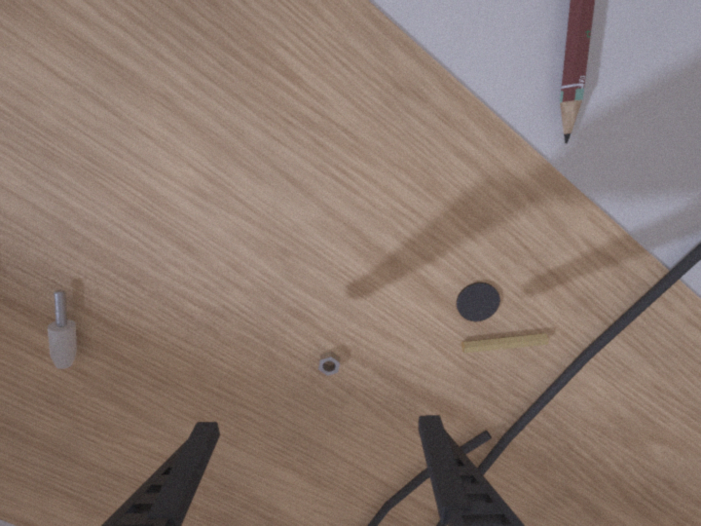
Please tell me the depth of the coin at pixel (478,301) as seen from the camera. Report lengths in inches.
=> 6.1 inches
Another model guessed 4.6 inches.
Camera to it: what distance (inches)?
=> 6.1 inches
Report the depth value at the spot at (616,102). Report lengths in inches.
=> 5.1 inches
